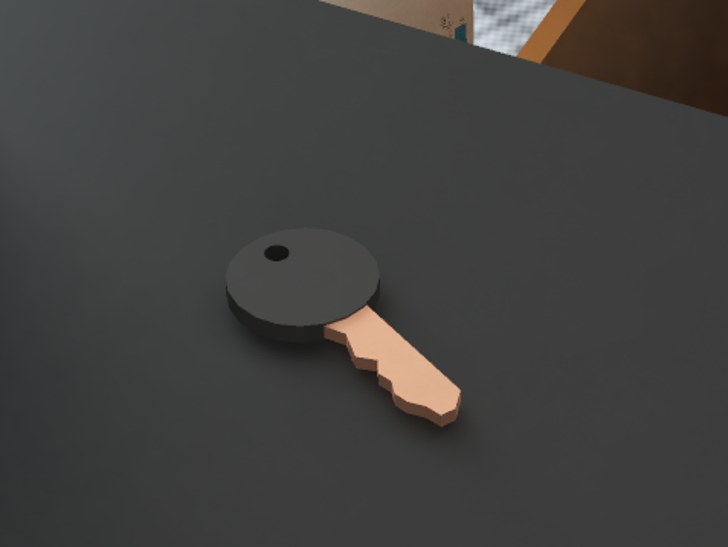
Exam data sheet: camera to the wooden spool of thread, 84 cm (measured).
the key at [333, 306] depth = 93.3 cm
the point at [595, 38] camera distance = 126.4 cm
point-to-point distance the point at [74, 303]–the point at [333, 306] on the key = 4.1 cm
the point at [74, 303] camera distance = 94.1 cm
